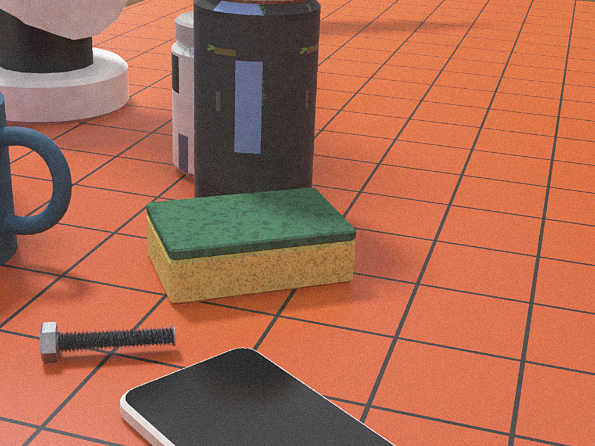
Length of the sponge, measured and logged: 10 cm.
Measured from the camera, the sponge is 41.3 cm away.
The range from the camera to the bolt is 36.8 cm.
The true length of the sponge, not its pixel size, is 10 cm.
